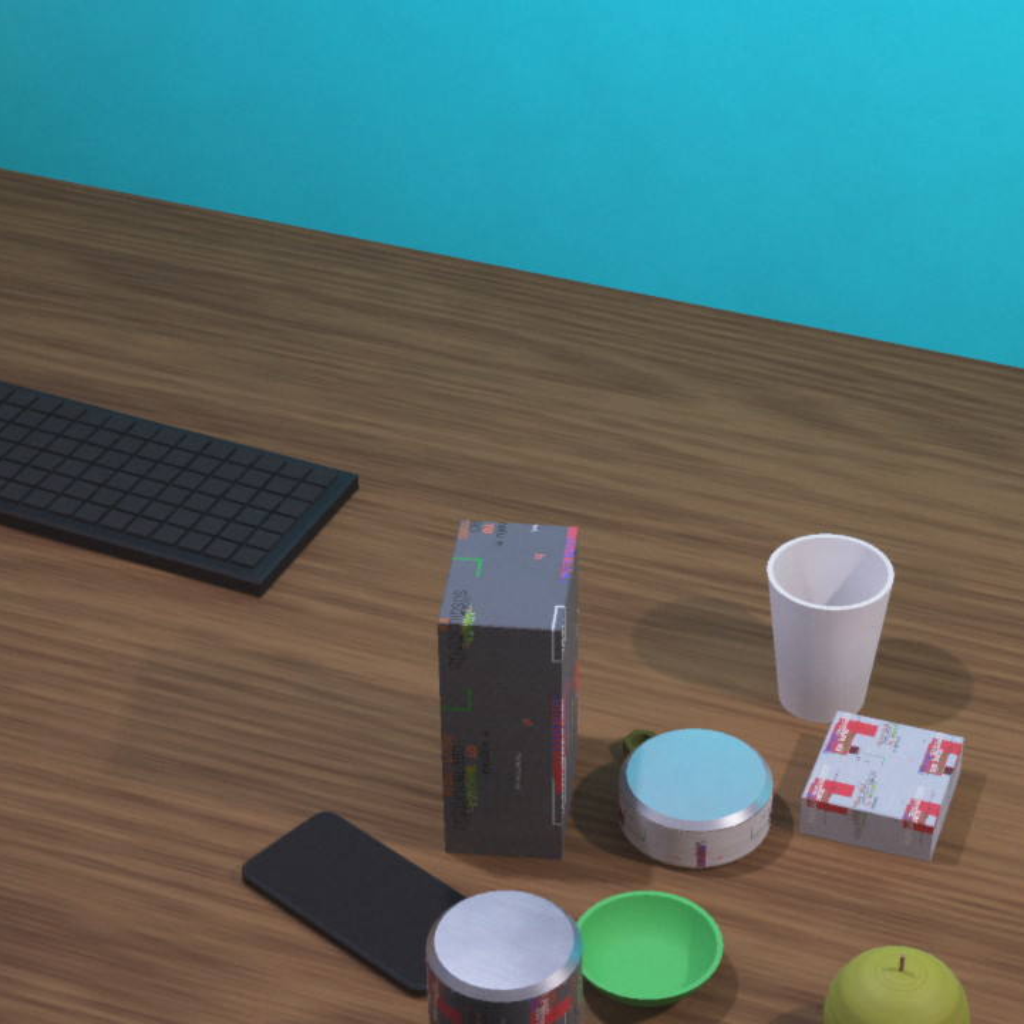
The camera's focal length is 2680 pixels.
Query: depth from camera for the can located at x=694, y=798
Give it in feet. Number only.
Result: 4.8
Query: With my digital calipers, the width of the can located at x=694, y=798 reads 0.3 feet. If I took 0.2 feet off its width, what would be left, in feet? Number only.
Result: 0.1
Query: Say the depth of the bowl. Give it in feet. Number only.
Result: 5.1
